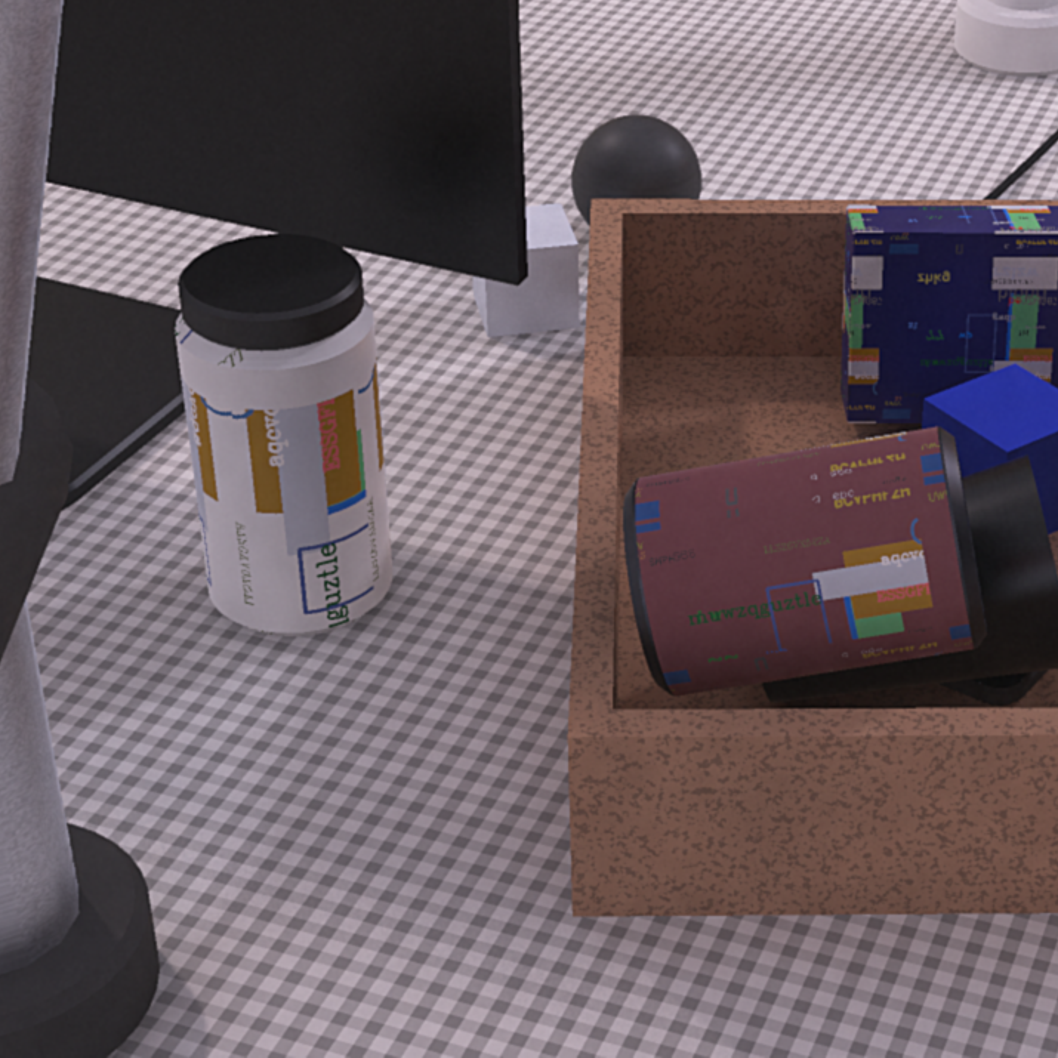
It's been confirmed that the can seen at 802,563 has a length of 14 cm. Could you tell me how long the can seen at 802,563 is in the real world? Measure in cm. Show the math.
Actual size ≈ 14.0 cm (from the question)
So the length is 14.0 cm.
